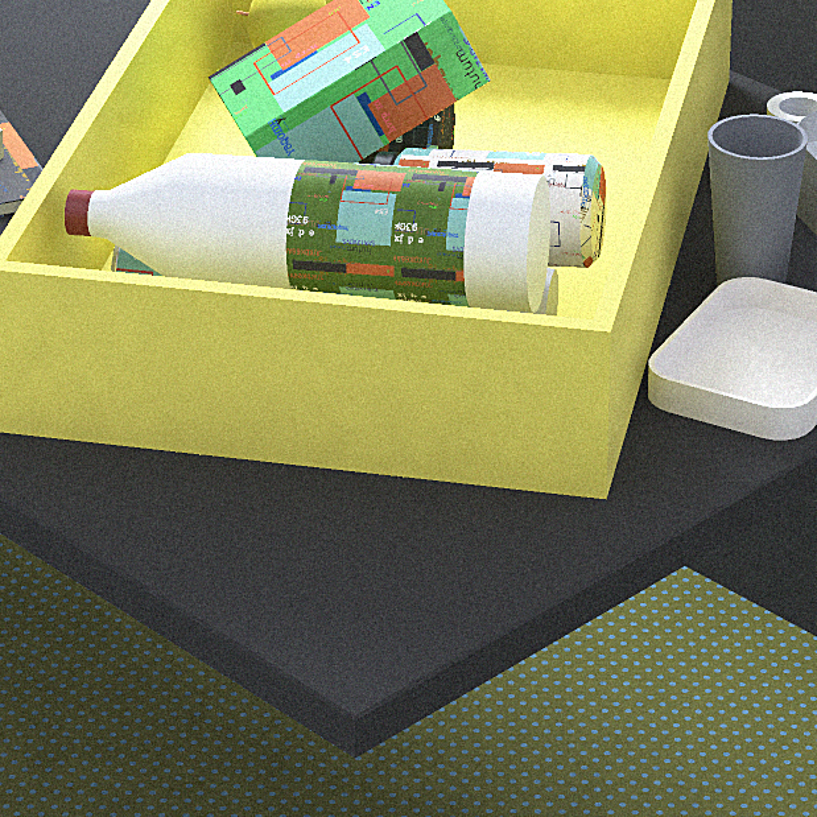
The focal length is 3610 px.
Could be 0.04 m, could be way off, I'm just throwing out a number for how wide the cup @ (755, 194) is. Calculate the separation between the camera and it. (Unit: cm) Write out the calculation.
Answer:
Actual size ≈ 5.7 cm
Endpoints: (711, 201), (797, 197)
Apparent size = √((797 - 711)² + (201 - 197)²) = 86 px
Distance from the camera = focal length × actual size / apparent size = 3610 × 5.7 / 86 = 239.3 cm
